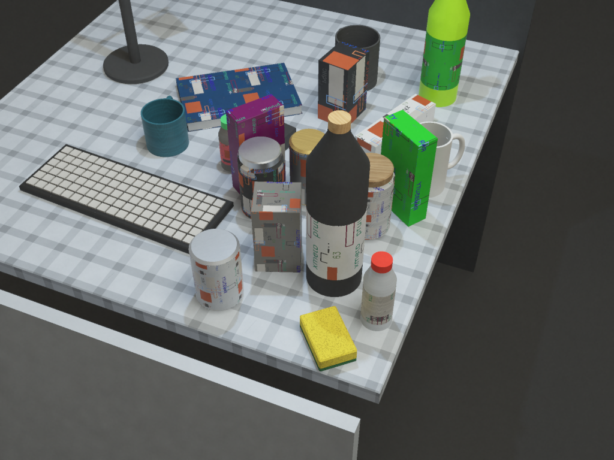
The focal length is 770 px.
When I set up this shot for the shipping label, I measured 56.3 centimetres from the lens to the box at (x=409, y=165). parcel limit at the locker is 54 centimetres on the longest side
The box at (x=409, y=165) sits 56.3 centimetres from the camera.
